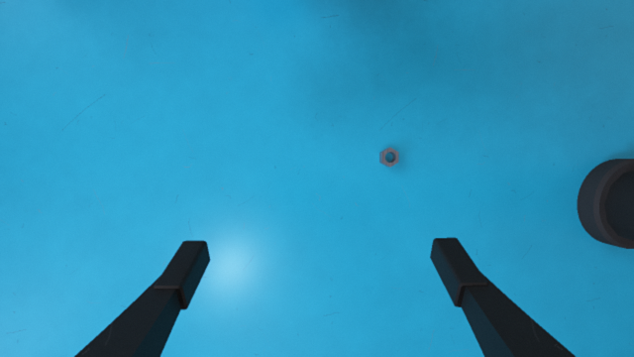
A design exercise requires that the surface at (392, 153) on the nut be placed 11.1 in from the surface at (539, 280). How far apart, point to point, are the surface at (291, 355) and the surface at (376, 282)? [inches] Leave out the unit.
4.3
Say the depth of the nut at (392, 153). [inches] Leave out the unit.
11.4
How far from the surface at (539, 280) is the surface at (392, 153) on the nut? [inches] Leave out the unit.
8.1
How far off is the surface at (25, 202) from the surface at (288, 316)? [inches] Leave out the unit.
10
